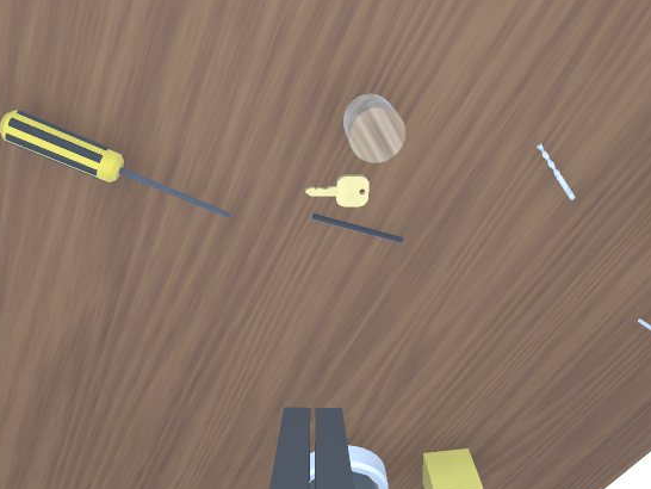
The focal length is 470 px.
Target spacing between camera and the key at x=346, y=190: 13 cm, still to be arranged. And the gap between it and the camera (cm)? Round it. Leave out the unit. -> 31
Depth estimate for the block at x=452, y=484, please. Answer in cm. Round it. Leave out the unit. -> 41
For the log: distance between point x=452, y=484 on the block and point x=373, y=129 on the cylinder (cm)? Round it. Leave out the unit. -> 33
